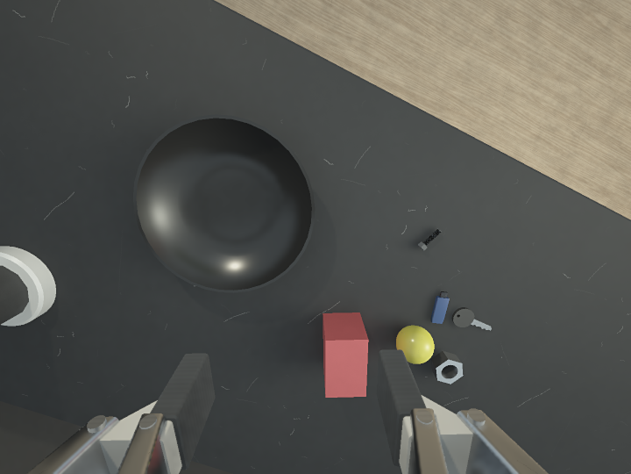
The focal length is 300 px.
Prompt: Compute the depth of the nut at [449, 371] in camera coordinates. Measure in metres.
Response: 0.387 metres

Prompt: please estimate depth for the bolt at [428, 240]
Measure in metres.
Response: 0.337 metres

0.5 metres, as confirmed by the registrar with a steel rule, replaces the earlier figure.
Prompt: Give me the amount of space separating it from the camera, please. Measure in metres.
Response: 0.5 metres

